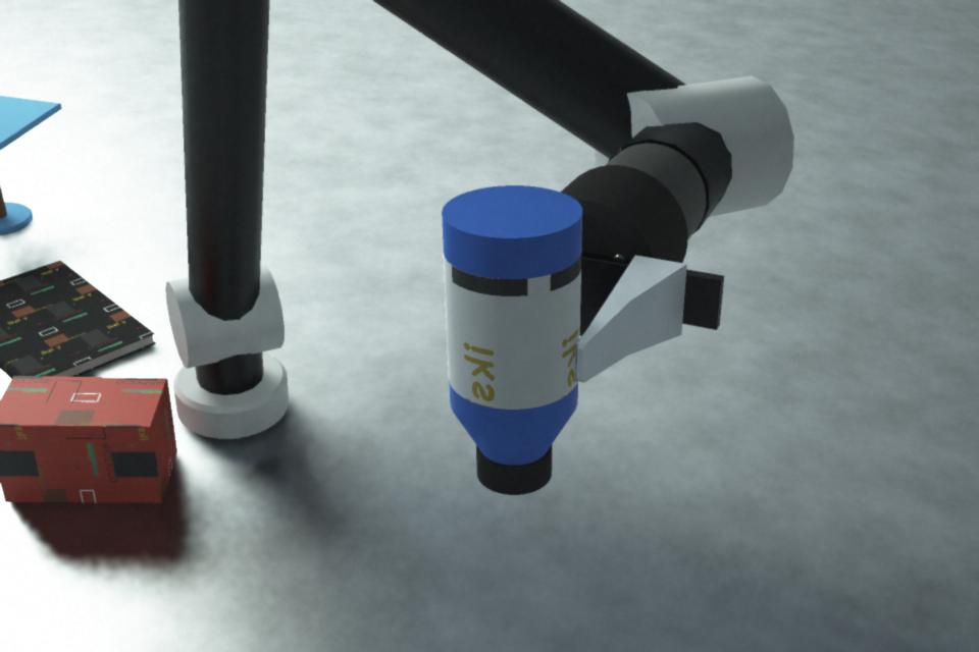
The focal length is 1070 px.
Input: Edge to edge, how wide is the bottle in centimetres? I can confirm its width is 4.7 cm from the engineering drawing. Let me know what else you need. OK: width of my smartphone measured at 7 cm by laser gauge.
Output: 4.7 cm
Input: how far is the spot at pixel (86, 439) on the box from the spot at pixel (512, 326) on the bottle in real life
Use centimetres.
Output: 55 cm
